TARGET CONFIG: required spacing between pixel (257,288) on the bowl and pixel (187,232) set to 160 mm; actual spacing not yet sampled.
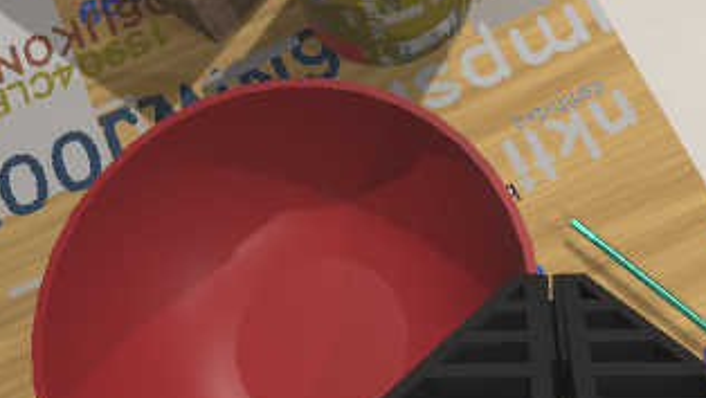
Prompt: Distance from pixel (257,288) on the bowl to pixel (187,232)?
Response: 31 mm

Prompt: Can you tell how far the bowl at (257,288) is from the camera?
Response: 355 mm

